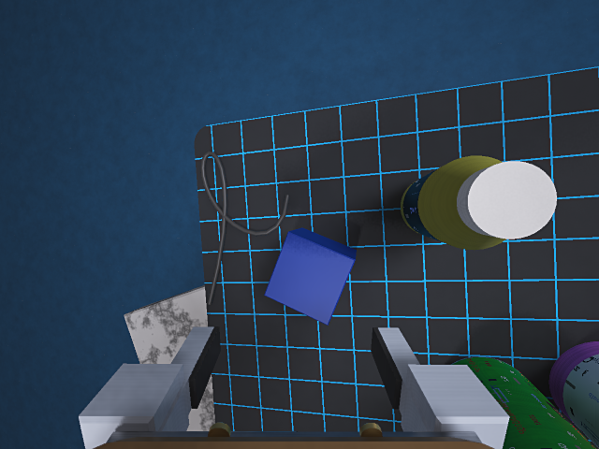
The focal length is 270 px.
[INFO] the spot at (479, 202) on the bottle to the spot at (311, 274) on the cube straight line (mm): 115
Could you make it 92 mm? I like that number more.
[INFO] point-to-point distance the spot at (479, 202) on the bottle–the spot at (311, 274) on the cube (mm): 115
